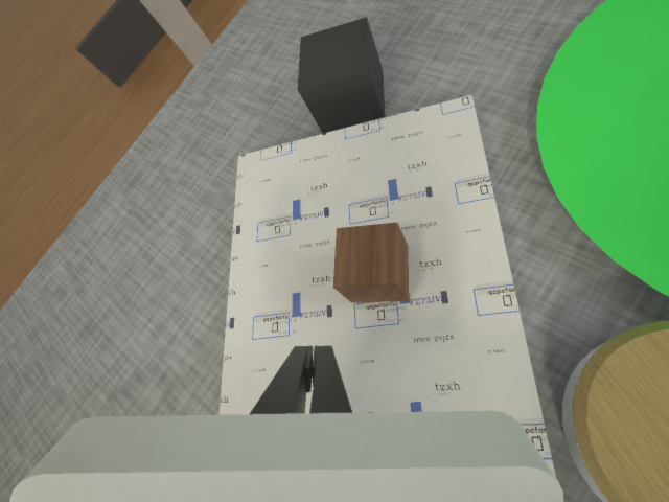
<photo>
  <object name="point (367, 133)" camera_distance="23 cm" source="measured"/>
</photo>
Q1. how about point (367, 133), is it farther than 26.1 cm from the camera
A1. no

